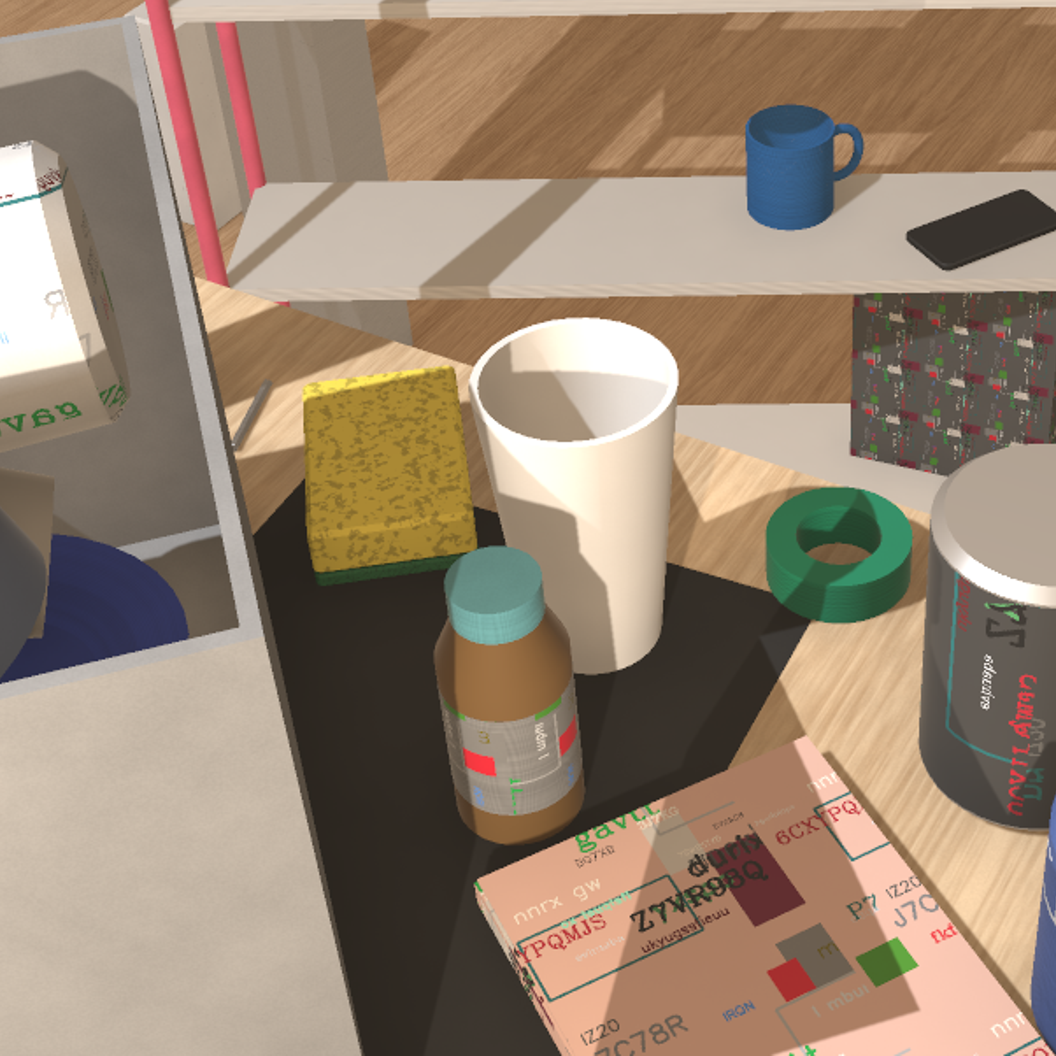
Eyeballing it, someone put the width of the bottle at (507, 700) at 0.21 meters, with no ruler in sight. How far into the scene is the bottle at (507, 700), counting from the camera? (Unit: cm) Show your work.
Real span: about 4.2 cm
Edges: (440, 705), (574, 685)
Span in pixels = sqrt((574 - 440)^2 + (705 - 685)^2) = 135 px
Focal length: about 2020 px
Distance = focal length * real span / span in pixels = 2020 * 4.2 / 135 = 62.8 cm
